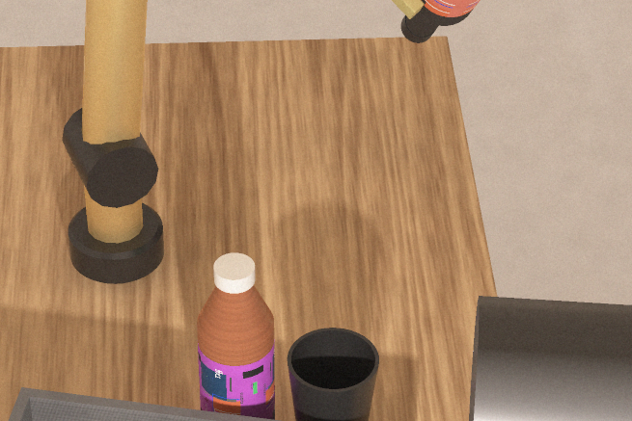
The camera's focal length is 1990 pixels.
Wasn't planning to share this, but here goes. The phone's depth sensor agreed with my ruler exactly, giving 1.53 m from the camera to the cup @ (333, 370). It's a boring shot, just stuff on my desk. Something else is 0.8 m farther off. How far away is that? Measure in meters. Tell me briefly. That would be 2.33 m.
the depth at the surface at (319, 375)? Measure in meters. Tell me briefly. It's 1.53 m away.
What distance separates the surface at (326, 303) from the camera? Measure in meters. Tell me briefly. 1.68 m.
